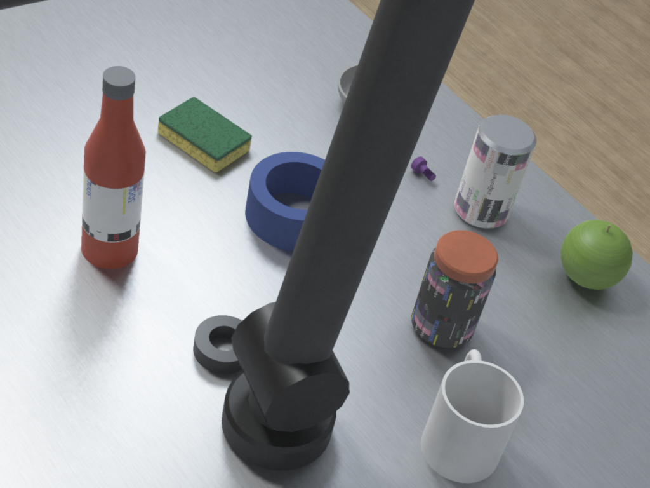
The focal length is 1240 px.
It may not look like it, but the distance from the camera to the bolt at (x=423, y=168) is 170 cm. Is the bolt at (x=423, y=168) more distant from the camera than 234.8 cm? no
